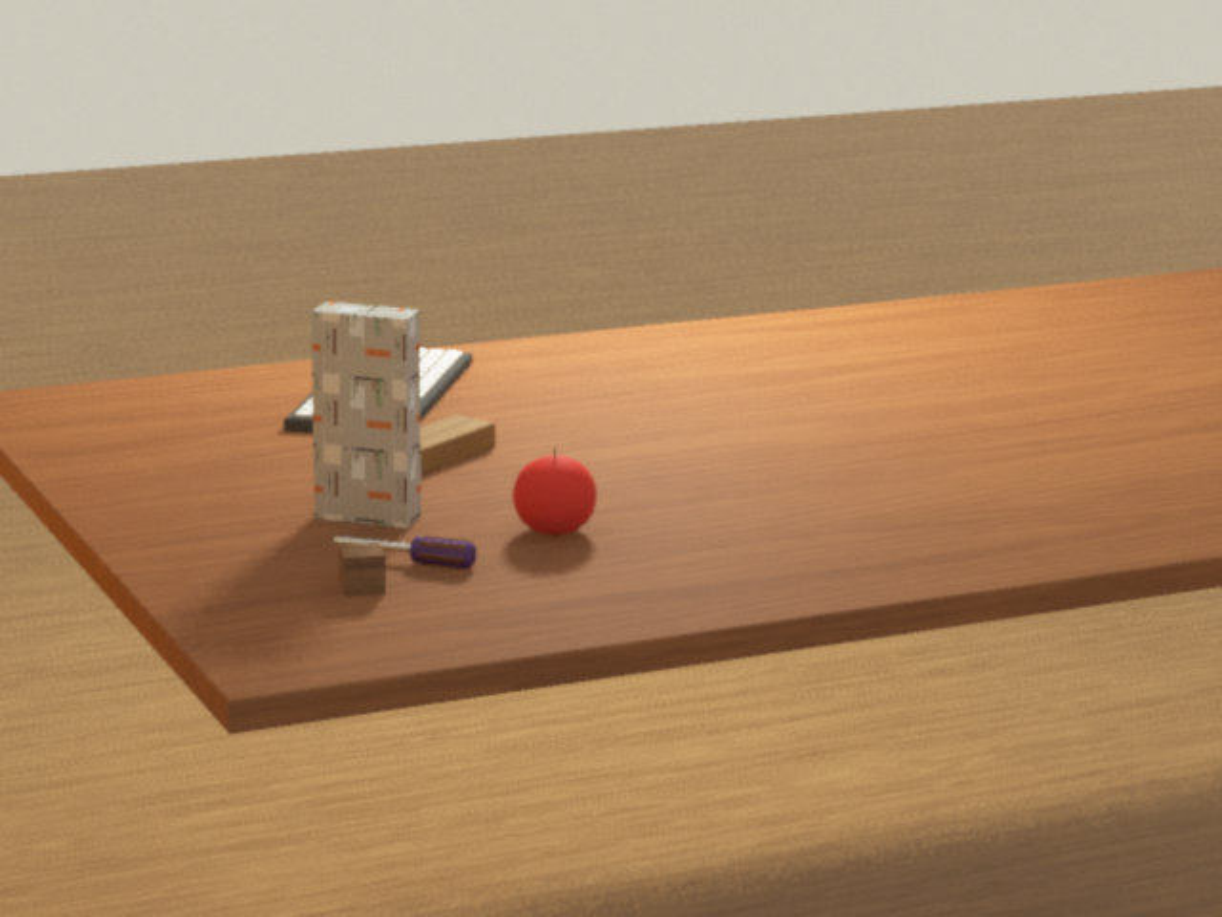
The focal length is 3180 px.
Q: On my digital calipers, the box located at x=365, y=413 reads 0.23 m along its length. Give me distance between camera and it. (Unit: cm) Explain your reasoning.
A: Actual size = 23.0 cm (given)
Opposite edges: (365, 306), (365, 522)
Apparent size = 522 - 306 = 216 px
Distance = focal length · actual size / apparent size = 3180 · 23.0 / 216 = 338.6 cm
